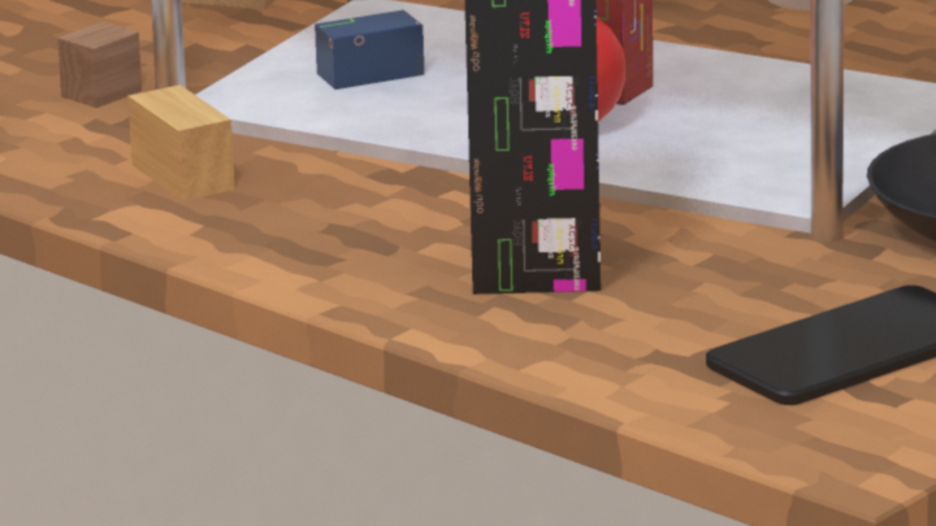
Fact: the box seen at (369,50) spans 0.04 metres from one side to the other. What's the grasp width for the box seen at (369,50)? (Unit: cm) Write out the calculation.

Actual size ~ 4.0 cm (given)
Answer: 4.0 cm
